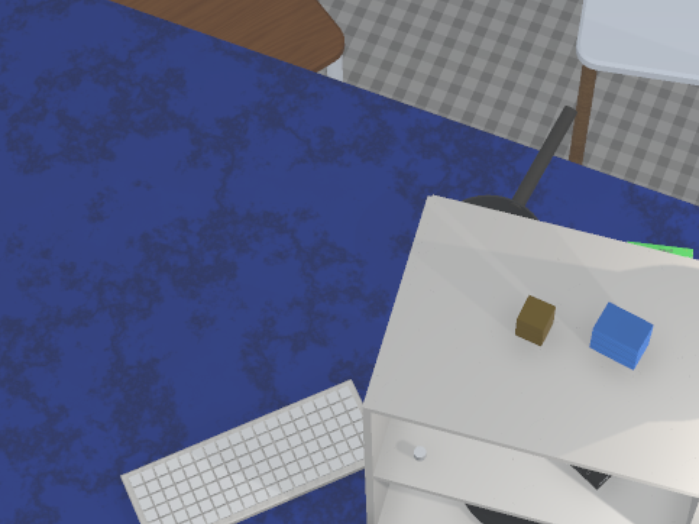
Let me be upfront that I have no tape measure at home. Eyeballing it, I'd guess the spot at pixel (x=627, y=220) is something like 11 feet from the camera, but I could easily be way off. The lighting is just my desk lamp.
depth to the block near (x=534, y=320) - 8.4 feet
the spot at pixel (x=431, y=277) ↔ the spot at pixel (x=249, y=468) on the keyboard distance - 1.7 feet
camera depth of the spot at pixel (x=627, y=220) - 10.5 feet
